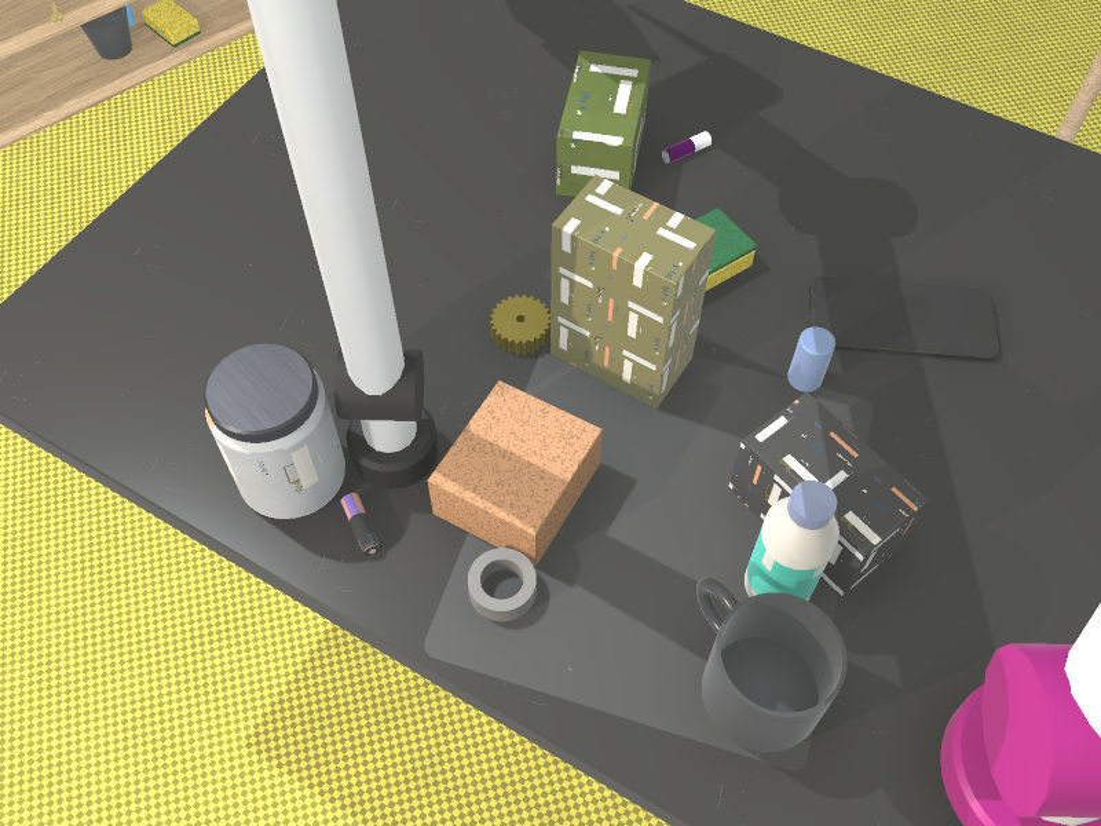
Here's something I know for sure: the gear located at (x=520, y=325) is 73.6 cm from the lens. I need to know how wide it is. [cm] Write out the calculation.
Distance ~ 73.6 cm (given)
Endpoints: (490, 324), (549, 324)
Size in the image = 549 - 490 = 59 px
Focal length ~ 1100 px
Actual size = distance * size in the image / focal length = 73.6 * 59 / 1100 = 3.9 cm
